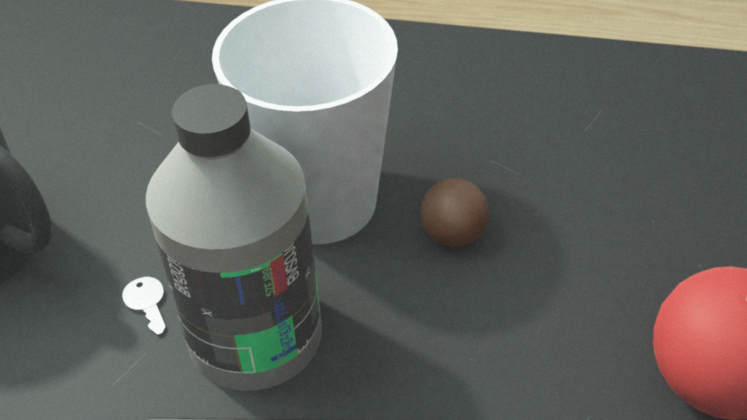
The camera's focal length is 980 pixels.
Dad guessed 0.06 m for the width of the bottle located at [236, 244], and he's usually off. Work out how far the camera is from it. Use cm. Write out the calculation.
Physical size ≈ 6.6 cm
Endpoints: (161, 257), (308, 215)
Size in pixels = sqrt((308 - 161)^2 + (257 - 215)^2) = 153 px
Distance from the camera = focal length * physical size / size in pixels = 980 * 6.6 / 153 = 42.3 cm
